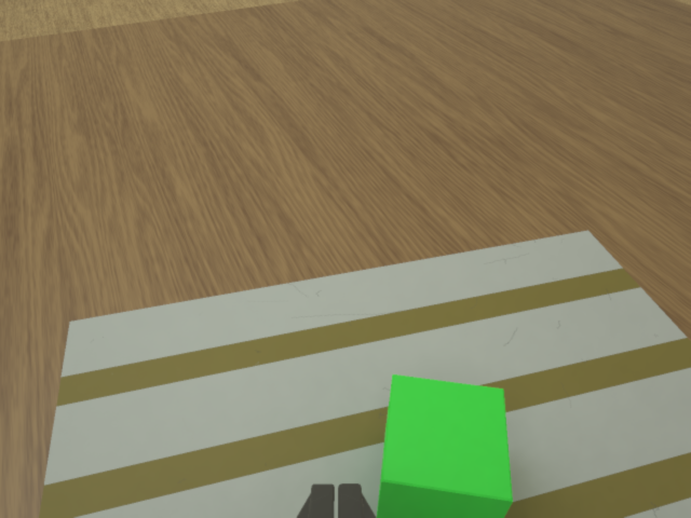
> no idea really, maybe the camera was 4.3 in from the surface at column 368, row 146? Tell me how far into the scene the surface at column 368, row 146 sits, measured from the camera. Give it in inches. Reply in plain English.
In camera coordinates, the surface at column 368, row 146 has a depth of 15.2 in.
